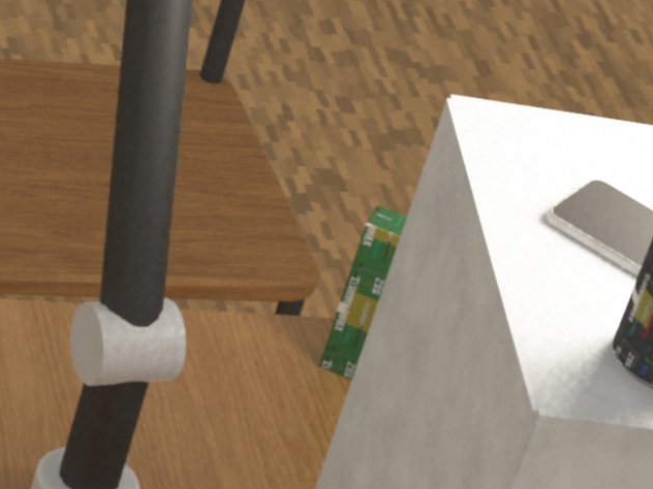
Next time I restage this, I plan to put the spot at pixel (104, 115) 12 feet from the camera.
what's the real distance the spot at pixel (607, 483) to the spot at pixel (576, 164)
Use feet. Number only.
1

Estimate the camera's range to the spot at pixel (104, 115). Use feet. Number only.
12.3

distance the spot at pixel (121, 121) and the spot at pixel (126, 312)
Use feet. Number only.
0.5

